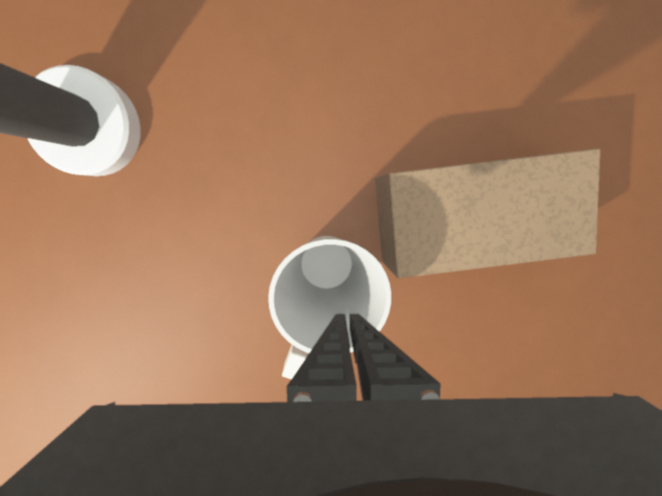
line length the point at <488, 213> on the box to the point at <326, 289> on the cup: 162 millimetres
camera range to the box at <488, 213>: 238 millimetres
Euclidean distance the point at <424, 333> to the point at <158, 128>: 338 millimetres
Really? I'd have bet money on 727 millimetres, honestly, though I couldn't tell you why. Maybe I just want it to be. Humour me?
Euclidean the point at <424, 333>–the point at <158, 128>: 338 millimetres
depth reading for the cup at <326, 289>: 301 millimetres
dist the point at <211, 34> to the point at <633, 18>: 390 millimetres
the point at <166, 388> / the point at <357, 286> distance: 241 millimetres
